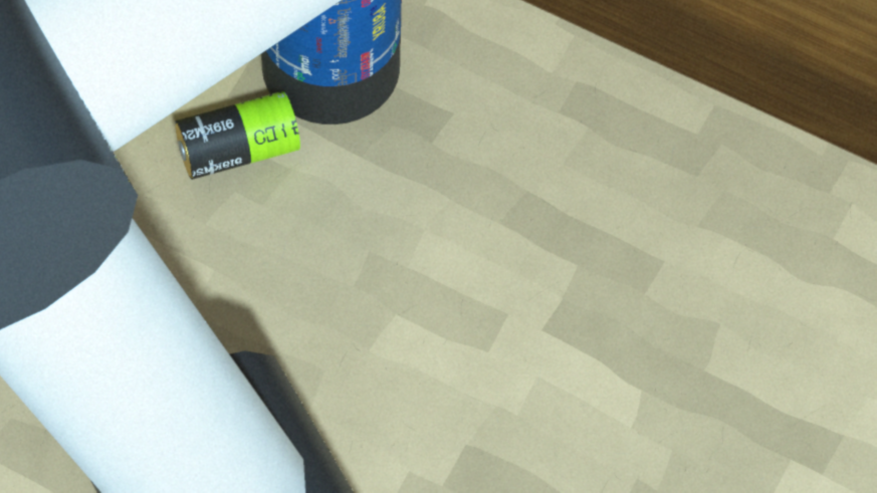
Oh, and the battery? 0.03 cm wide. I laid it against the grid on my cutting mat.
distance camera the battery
roughly 2.14 meters
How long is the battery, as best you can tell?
roughly 0.06 meters
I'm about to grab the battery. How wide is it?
That 0.03 cm doesn't fit this picture. I'd estimate 0.03 meters.
